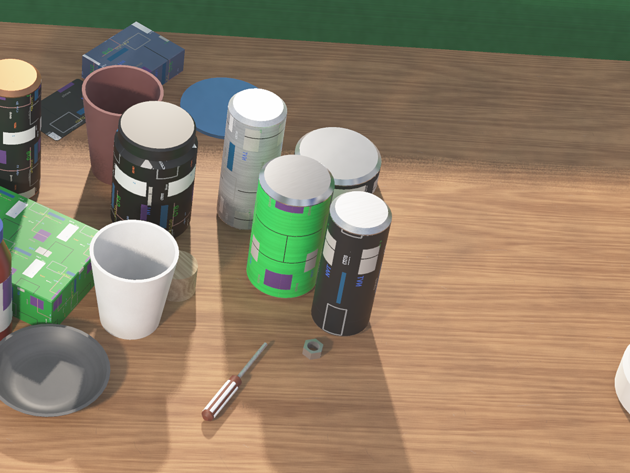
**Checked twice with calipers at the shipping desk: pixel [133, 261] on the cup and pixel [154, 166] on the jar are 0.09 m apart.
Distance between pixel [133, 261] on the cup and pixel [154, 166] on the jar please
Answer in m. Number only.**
0.09

